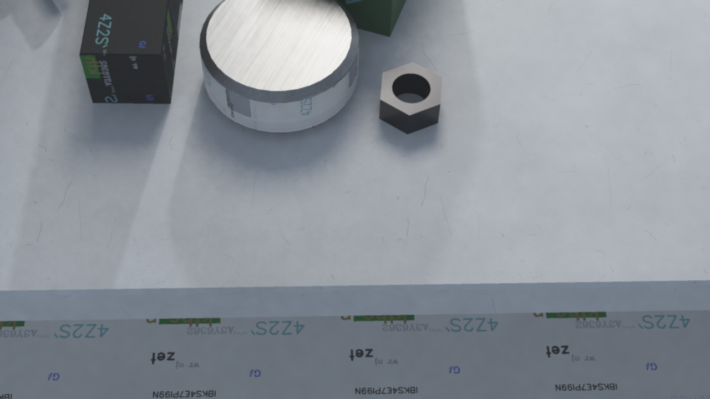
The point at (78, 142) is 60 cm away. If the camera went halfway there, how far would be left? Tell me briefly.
That comes to 30 cm.
